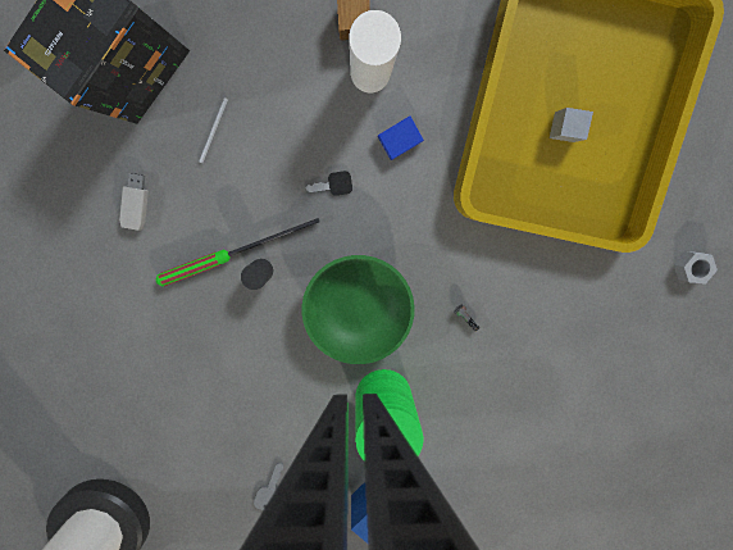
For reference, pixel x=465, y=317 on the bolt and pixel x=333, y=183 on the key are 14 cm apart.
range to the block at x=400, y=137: 31 cm
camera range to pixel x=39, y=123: 32 cm
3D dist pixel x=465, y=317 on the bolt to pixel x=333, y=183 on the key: 14 cm
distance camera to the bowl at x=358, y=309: 34 cm
